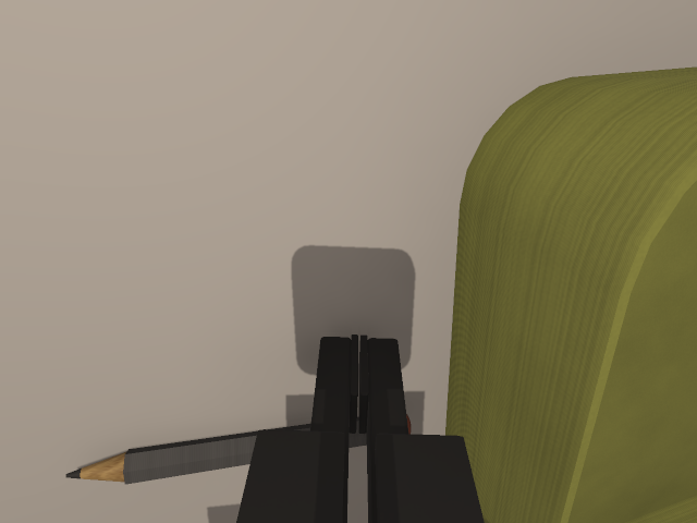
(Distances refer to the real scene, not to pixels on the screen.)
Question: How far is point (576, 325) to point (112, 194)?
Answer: approx. 0.109 m

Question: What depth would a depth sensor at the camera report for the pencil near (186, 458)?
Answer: approx. 0.127 m

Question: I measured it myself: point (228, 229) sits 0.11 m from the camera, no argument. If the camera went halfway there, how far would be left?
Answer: 0.055 m

